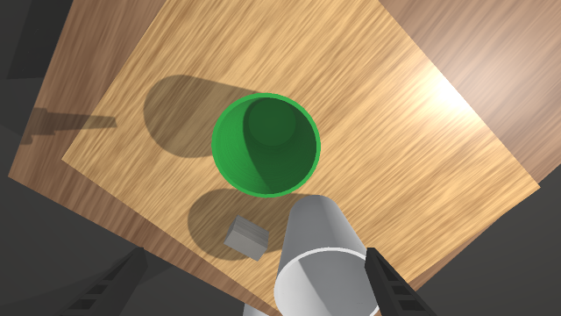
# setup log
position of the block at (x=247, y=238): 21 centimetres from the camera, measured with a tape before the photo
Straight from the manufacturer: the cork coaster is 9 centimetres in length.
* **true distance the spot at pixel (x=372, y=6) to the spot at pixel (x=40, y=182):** 29.4 centimetres
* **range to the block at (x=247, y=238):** 21 centimetres
